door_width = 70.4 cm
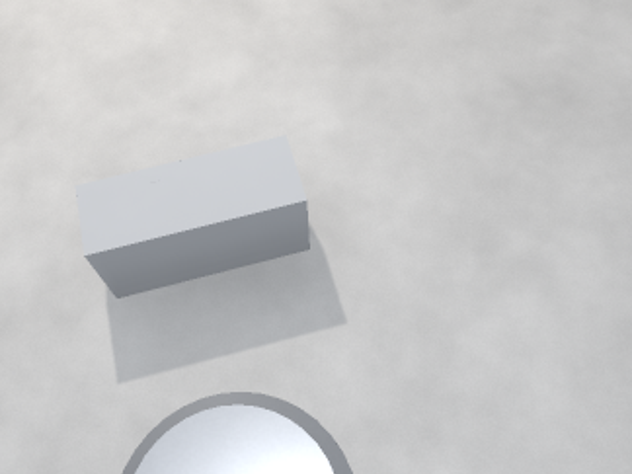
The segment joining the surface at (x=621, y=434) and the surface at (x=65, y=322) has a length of 25.1 cm.
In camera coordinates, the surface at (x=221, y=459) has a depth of 12.9 cm.
